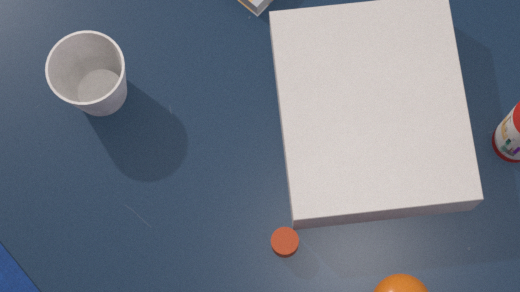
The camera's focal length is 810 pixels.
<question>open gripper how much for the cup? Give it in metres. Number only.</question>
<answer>0.097</answer>
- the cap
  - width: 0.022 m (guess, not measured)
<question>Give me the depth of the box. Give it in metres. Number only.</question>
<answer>0.939</answer>
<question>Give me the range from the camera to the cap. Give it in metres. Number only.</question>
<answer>0.939</answer>
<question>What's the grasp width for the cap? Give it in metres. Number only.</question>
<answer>0.032</answer>
